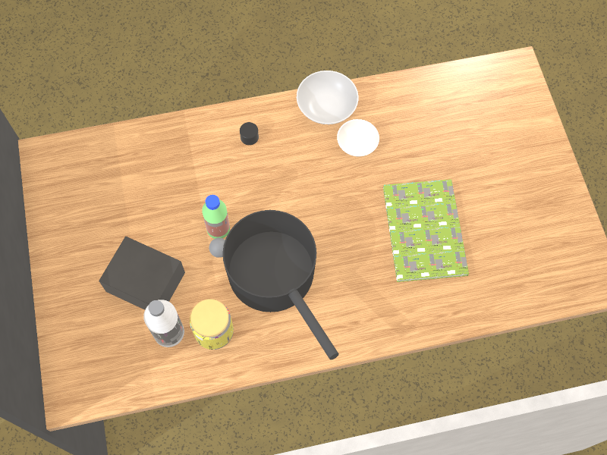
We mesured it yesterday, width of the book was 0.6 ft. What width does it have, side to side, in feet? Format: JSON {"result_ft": 0.6}
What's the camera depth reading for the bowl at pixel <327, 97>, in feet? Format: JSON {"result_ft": 7.5}
